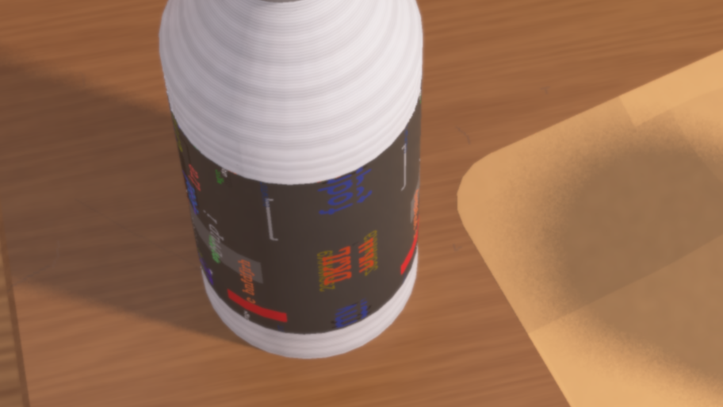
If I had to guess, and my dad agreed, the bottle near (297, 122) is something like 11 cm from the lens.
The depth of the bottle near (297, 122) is 40 cm.
